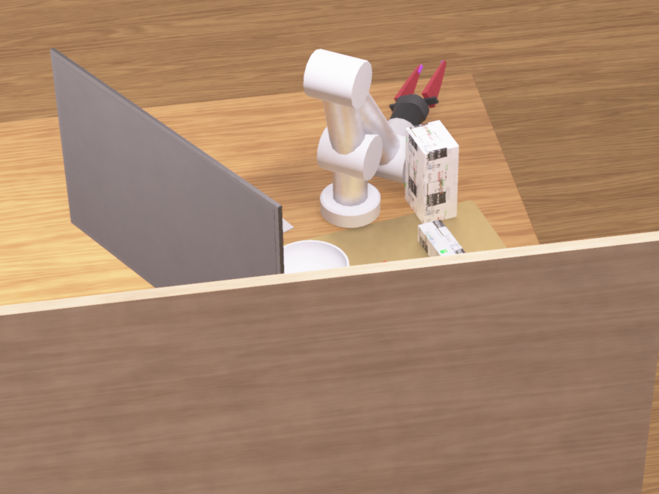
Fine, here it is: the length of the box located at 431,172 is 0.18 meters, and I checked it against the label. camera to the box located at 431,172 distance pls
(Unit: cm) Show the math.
True size = 18.0 cm (as stated)
Endpoints: (431, 221), (432, 122)
Size in pixels = √((432 - 431)² + (221 - 122)²) = 99 px
Focal length ≈ 1980 px
Distance = focal length · true size / size in pixels = 1980 · 18.0 / 99 = 360.0 cm
